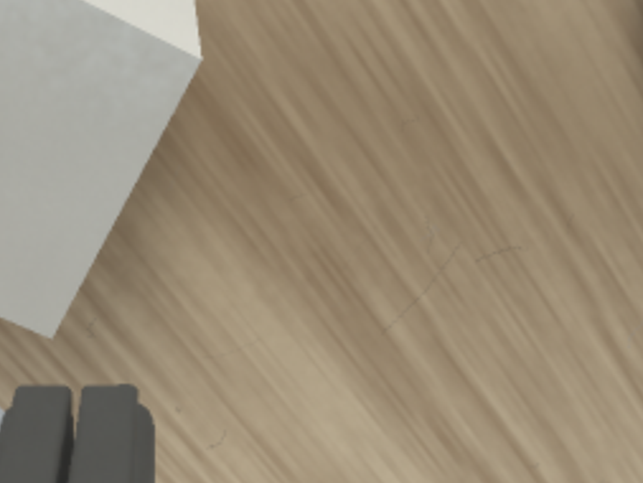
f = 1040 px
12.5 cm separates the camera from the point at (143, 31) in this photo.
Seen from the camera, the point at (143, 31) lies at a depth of 12.5 cm.
